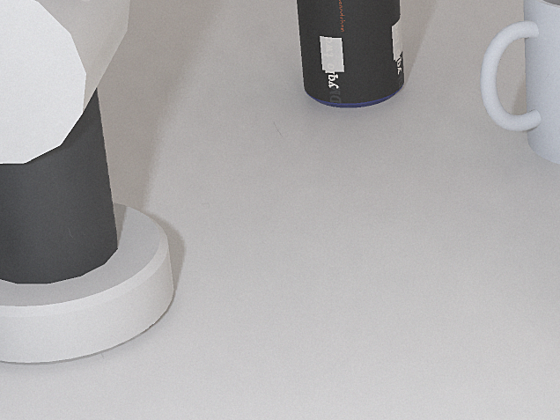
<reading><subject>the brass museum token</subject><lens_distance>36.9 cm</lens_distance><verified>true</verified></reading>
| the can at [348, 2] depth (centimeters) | 123.7 |
